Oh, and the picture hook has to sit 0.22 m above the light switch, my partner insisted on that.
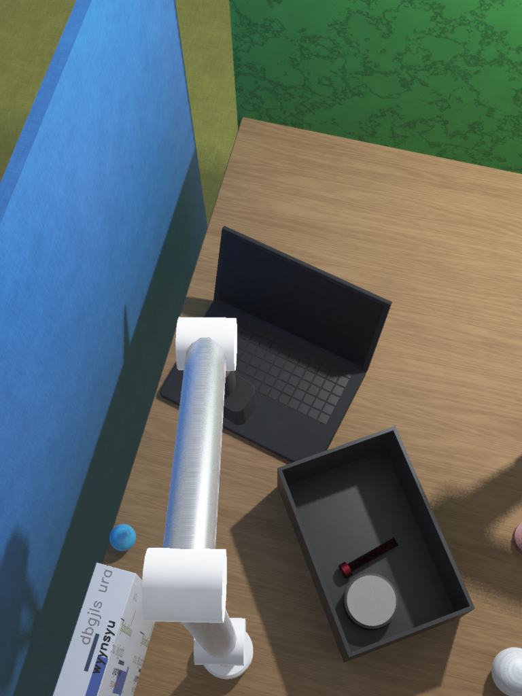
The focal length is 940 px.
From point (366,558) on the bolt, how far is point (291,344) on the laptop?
around 0.39 m

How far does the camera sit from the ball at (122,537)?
around 1.51 m

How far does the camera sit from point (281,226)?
around 1.77 m

